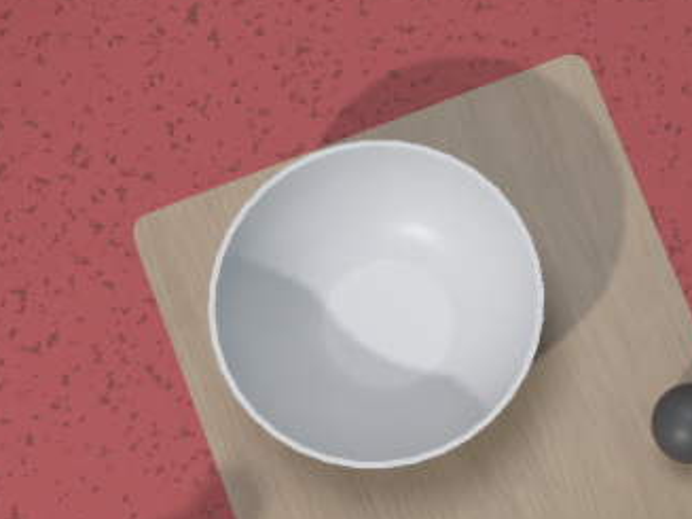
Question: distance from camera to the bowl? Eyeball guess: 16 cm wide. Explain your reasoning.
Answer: Real span ≈ 15.9 cm
Edges: (210, 303), (542, 303)
Span in pixels = 542 - 210 = 332 px
Focal length ≈ 1780 px
Distance from the camera = focal length * real span / span in pixels = 1780 * 15.9 / 332 = 85.2 cm
